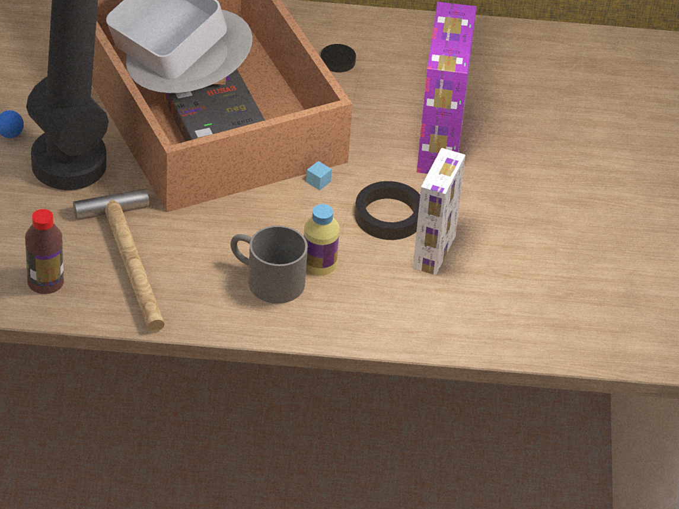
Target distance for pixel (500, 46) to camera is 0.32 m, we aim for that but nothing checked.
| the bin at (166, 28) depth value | 3.79 m |
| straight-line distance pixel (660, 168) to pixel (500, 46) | 0.37 m |
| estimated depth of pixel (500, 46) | 3.94 m |
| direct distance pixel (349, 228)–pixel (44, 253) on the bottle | 0.47 m |
